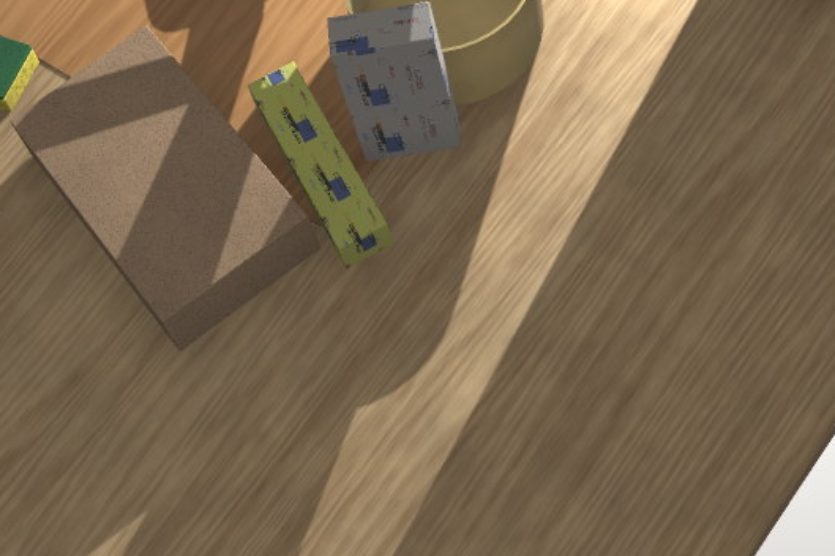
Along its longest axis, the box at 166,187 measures 0.9 ft.
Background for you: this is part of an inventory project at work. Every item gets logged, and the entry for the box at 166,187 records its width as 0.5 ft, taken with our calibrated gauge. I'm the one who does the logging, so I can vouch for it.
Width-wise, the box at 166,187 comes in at 0.5 ft.
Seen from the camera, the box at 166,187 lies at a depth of 5.7 ft.
